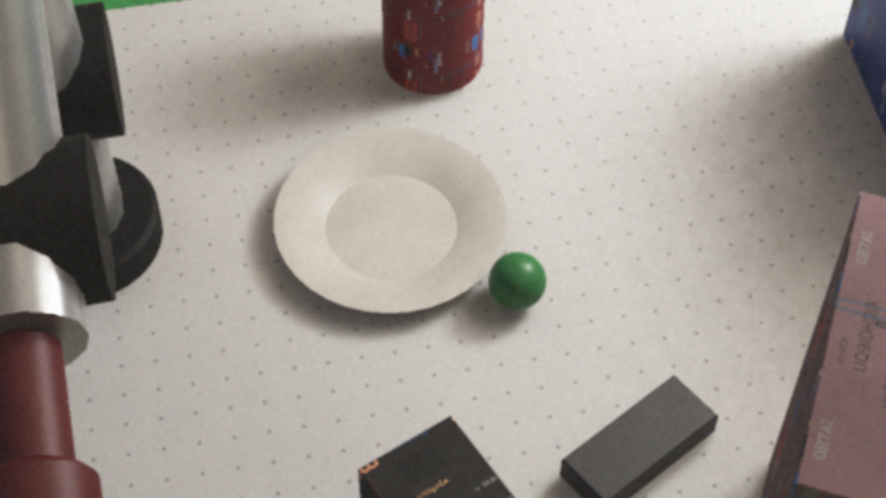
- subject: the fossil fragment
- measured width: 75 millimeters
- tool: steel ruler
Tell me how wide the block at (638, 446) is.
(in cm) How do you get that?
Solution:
Distance from the camera ≈ 108.1 cm
Endpoints: (617, 418), (661, 473)
Span in the image = √((661 − 617)² + (473 − 418)²) = 70 px
Focal length ≈ 1590 px
Actual span = distance from the camera × span in the image / focal length = 108.1 × 70 / 1590 = 4.8 cm
